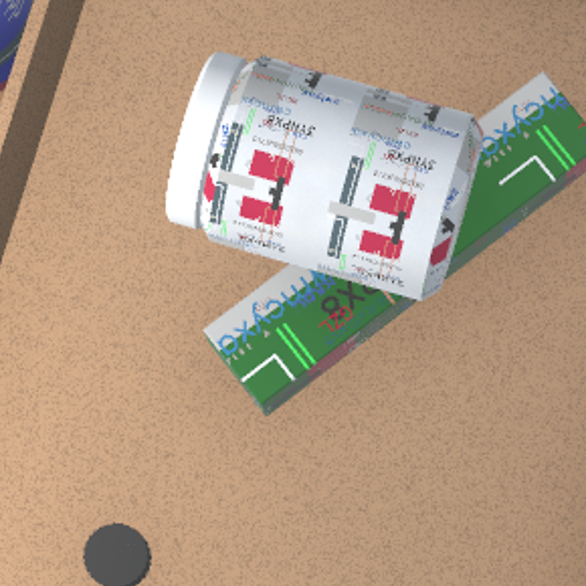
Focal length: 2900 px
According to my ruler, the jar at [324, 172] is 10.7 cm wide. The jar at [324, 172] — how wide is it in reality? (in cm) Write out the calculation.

Physical size: about 10.7 cm, as given
Answer: 10.7 cm
